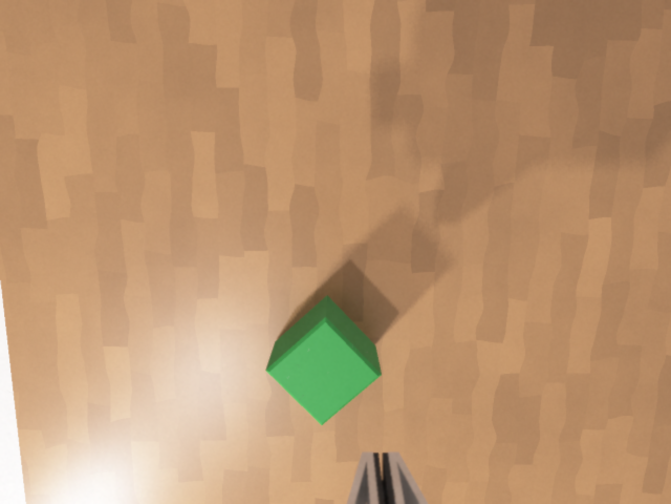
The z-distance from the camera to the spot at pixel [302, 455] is 0.252 m.
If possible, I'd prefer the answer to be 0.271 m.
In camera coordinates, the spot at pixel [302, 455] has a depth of 0.252 m.
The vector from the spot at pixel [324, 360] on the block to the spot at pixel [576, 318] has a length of 0.128 m.
